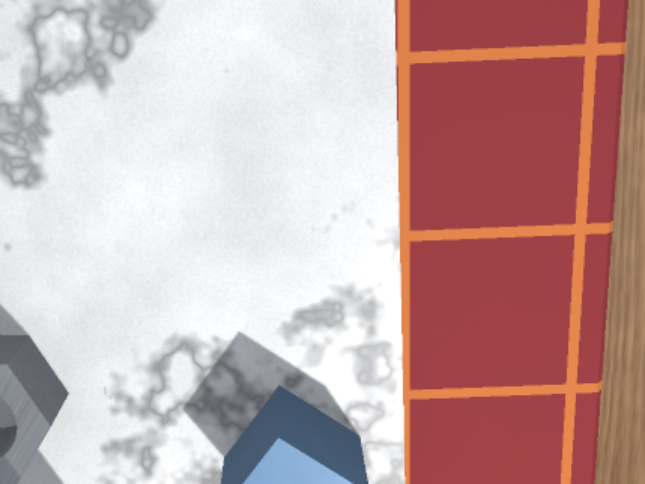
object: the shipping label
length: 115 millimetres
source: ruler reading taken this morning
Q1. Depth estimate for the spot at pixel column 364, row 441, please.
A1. 256 millimetres.

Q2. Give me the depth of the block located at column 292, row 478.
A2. 224 millimetres.

